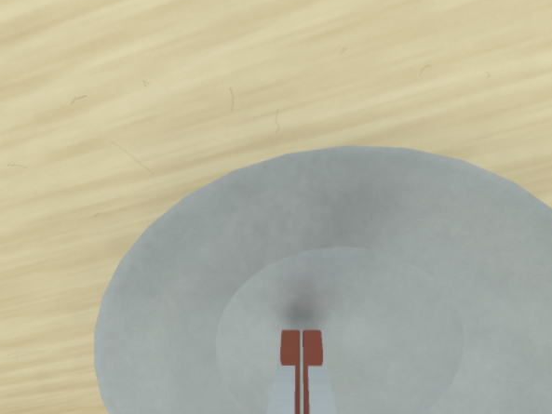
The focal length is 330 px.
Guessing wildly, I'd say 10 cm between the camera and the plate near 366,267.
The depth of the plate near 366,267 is 10.6 cm.
